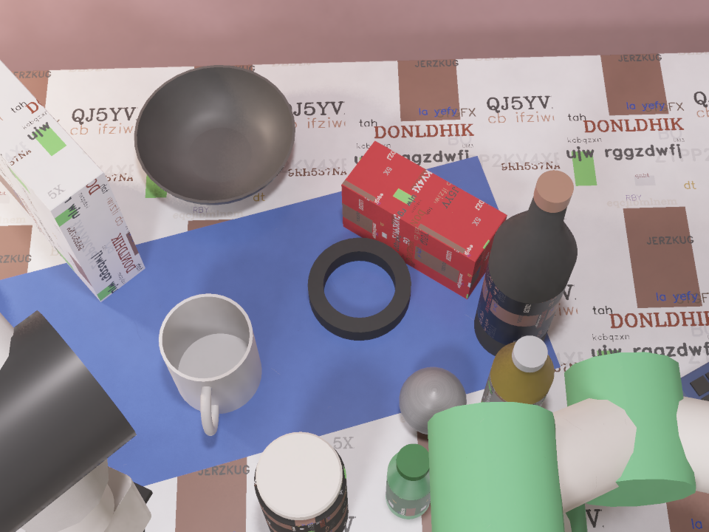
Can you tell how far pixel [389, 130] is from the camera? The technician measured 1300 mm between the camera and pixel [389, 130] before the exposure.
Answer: 1300 mm
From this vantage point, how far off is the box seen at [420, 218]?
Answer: About 1139 mm
